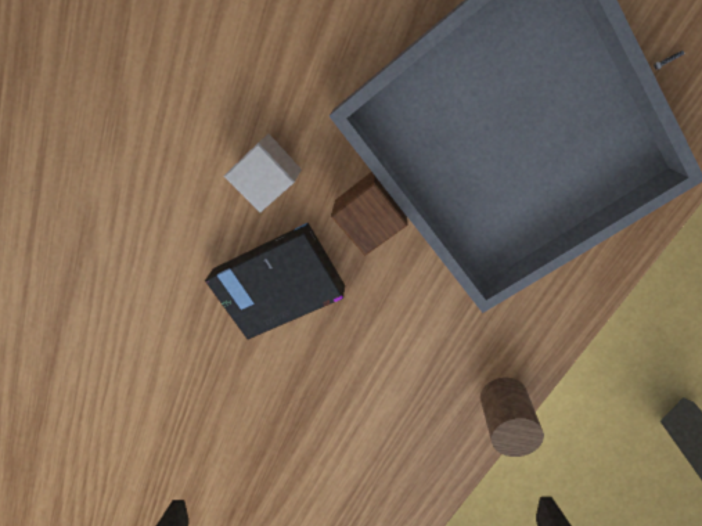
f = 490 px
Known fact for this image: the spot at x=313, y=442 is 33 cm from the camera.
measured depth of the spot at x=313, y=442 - 33 cm
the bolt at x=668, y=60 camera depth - 22 cm
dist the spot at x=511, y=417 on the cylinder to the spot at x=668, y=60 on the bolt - 19 cm
